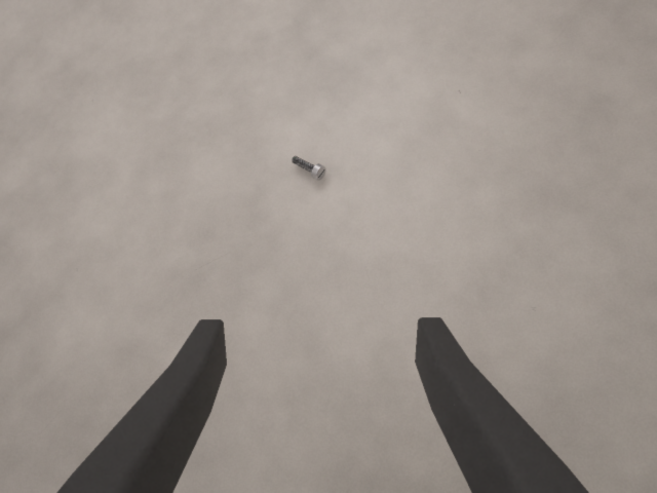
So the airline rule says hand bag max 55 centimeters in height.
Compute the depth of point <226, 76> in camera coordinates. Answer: 33.6 centimeters.
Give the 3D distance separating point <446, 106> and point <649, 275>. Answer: 14.2 centimeters.
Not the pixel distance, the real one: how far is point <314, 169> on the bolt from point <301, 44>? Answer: 11.2 centimeters.
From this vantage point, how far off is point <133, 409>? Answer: 11 centimeters.
